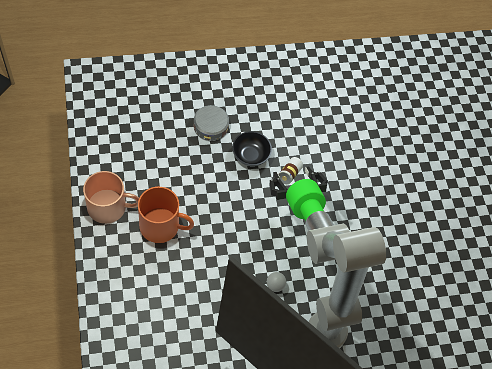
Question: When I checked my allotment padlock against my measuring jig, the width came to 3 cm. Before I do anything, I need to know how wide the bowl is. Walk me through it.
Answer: Depth ≈ 179.5 cm
Edge pixels: (238, 135), (265, 161)
Size in the image = √((265 - 238)² + (161 - 135)²) = 37 px
Focal length ≈ 750 px
Physical size = depth × size in the image / focal length = 179.5 × 37 / 750 = 8.9 cm
